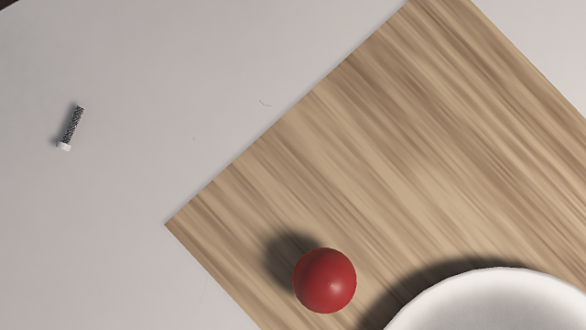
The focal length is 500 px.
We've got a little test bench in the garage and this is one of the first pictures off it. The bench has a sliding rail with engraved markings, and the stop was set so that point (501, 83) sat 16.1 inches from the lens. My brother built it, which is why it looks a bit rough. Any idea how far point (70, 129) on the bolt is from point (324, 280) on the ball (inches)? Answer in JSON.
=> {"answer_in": 8.5}
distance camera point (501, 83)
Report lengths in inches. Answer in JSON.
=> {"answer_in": 16.1}
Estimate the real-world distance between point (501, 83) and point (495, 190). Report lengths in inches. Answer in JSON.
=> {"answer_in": 3.4}
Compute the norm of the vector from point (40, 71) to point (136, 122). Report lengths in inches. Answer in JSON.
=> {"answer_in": 3.2}
